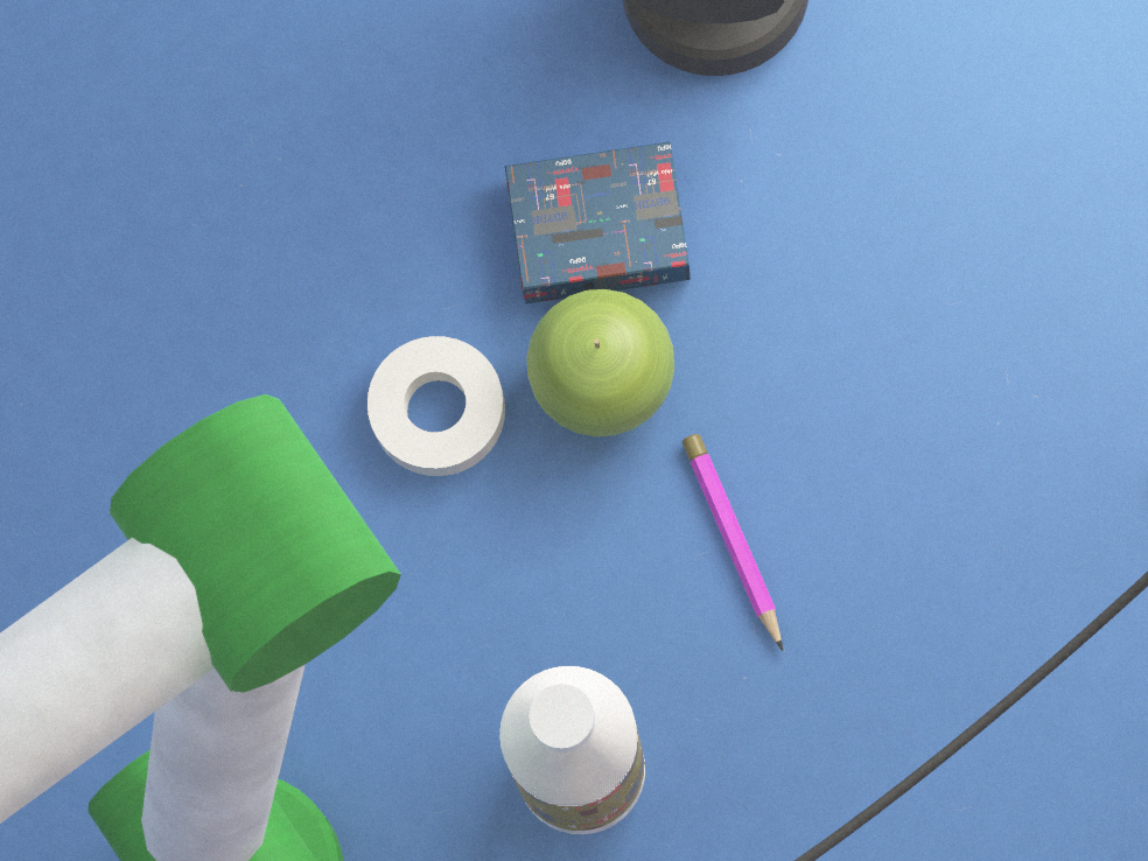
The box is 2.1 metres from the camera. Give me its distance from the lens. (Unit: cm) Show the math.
Distance = 210.0 cm (from the question)
So the depth is 210.0 cm.
